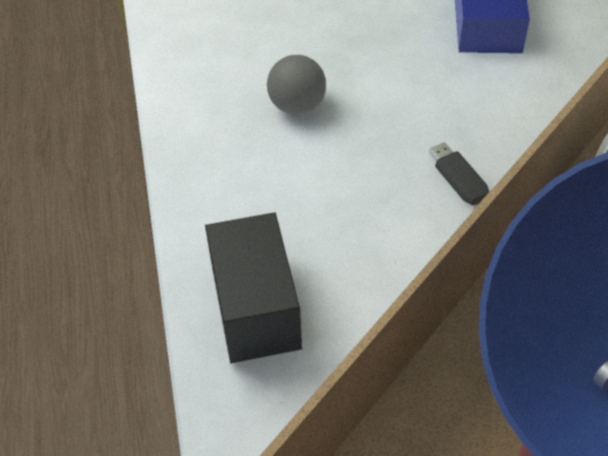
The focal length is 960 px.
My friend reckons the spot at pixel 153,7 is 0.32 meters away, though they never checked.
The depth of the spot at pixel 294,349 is 0.527 meters.
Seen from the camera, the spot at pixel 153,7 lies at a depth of 0.719 meters.
